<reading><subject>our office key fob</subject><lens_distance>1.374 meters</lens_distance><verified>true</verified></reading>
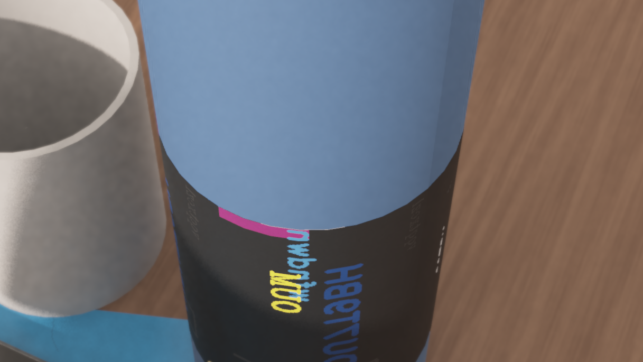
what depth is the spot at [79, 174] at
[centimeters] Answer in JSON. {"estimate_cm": 43.4}
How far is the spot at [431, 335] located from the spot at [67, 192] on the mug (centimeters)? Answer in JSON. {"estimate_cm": 15.3}
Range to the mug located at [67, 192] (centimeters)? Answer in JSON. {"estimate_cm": 43.7}
